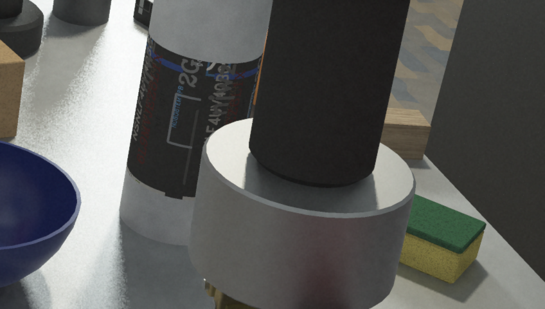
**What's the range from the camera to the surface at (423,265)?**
~111.5 centimetres

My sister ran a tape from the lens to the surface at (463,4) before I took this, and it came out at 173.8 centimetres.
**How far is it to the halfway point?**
86.9 centimetres

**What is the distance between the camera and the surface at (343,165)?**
~44 centimetres

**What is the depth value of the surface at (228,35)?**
~101 centimetres

